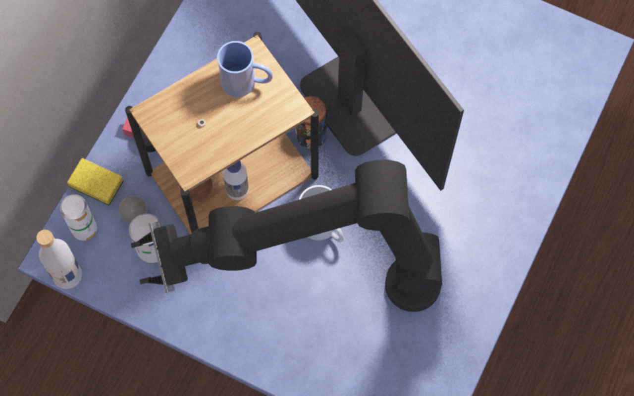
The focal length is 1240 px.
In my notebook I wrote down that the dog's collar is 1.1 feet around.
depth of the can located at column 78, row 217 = 8 feet
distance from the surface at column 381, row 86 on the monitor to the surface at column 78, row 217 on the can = 2.1 feet
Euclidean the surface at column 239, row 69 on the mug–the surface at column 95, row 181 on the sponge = 1.4 feet
